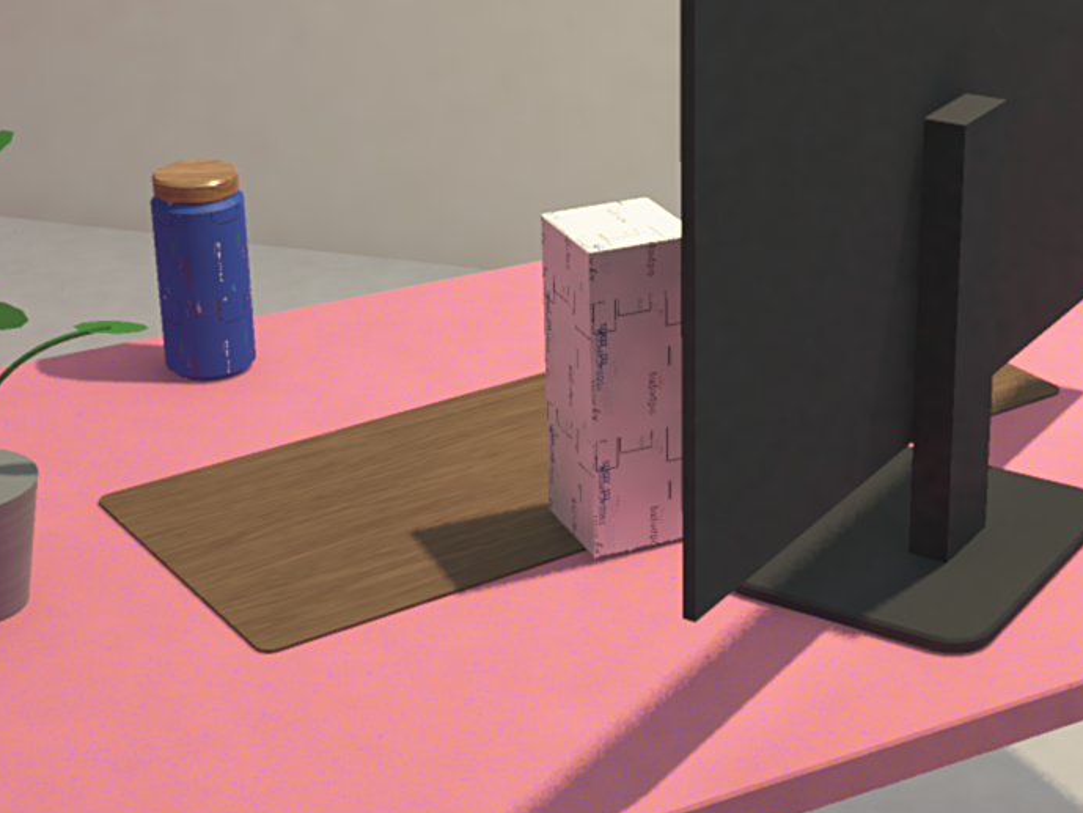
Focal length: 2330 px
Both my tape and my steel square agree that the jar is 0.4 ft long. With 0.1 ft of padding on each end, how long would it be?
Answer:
It works out to 0.6 ft.
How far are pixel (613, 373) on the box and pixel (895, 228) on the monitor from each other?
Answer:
Straight line: 0.5 ft.
